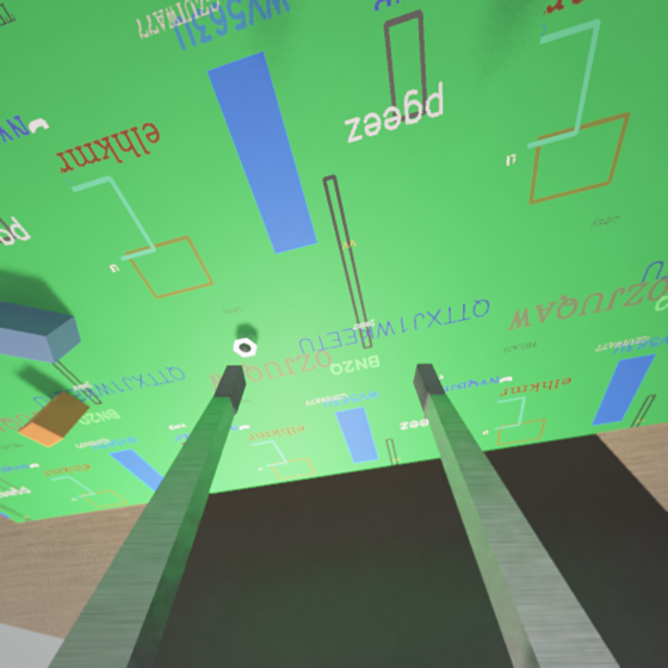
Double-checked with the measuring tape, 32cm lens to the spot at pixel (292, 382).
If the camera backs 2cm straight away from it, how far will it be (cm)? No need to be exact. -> 34cm.
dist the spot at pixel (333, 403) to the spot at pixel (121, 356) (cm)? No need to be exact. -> About 23cm.
